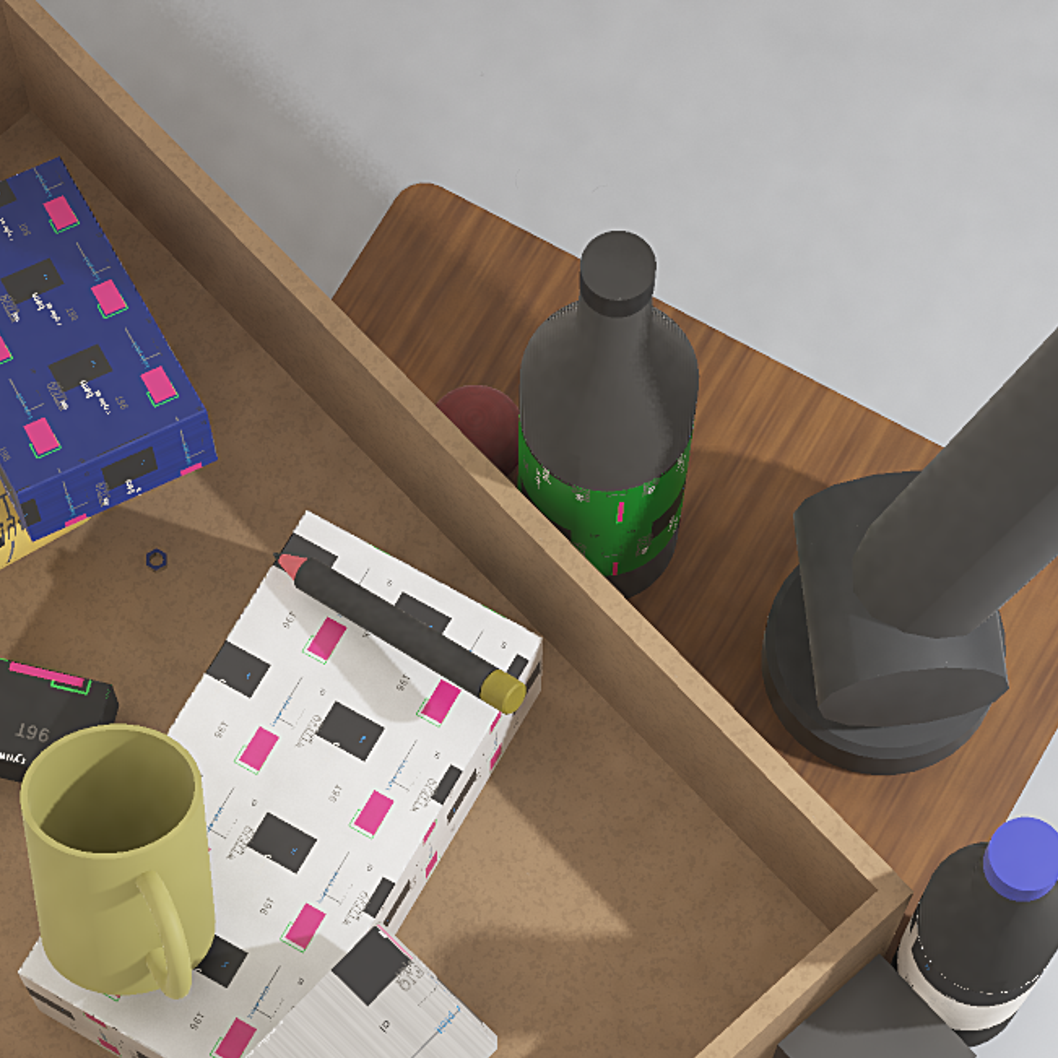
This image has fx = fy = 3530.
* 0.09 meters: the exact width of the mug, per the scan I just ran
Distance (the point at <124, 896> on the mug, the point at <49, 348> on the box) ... 0.35 meters
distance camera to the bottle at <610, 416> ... 1.8 meters
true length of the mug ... 0.14 meters
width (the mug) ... 0.09 meters
